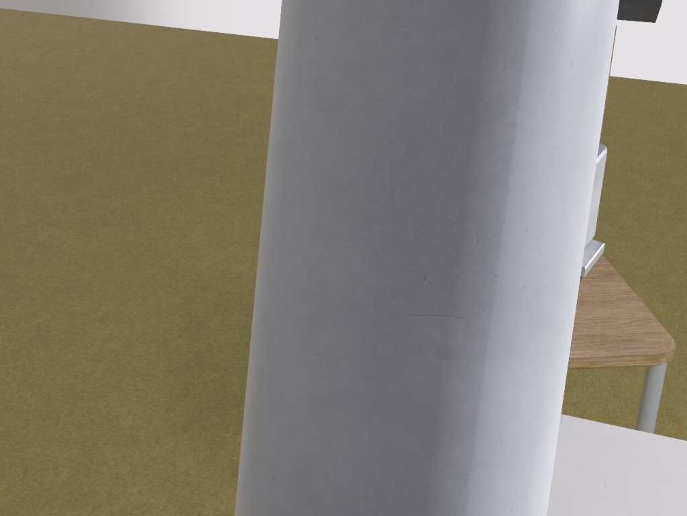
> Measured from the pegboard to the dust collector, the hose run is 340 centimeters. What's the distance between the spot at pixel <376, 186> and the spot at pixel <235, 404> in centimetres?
192.1 centimeters
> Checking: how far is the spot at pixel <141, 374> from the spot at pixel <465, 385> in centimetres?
204 centimeters
